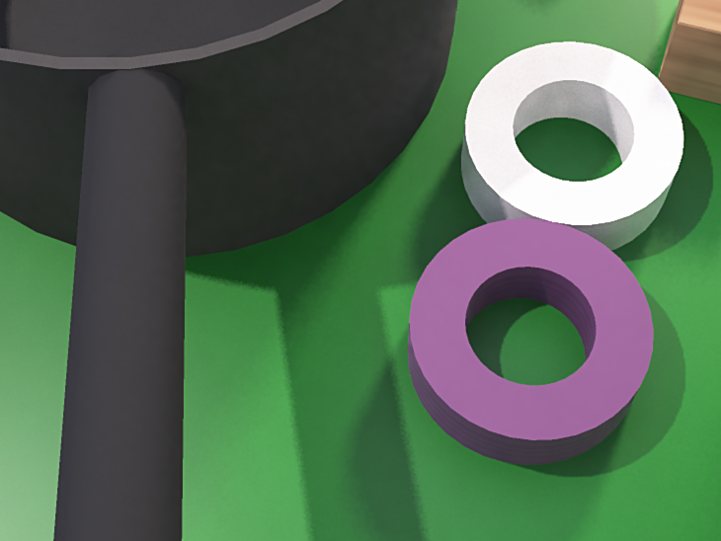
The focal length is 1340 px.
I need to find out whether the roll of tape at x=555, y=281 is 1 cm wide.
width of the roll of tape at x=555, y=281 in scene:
5.9 cm
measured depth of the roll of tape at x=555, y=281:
34.1 cm
